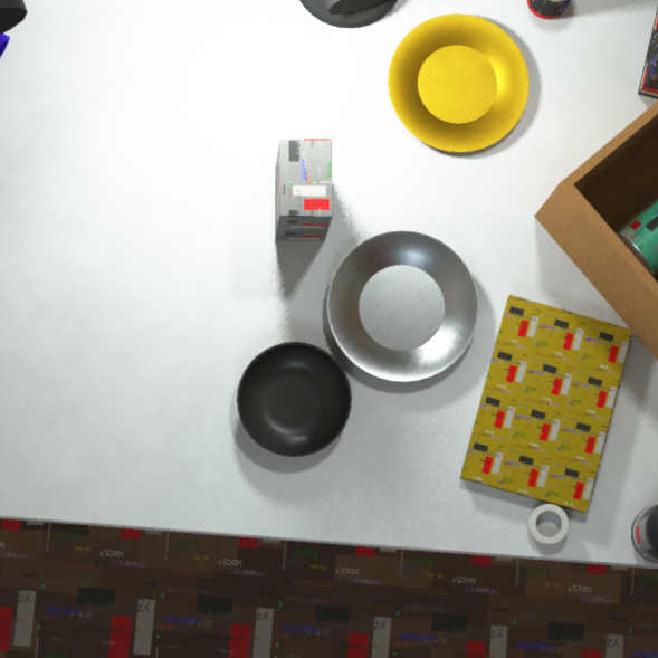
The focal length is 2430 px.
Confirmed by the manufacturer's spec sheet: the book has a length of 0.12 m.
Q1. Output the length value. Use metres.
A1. The longest visible dimension of the book is 0.12 m.

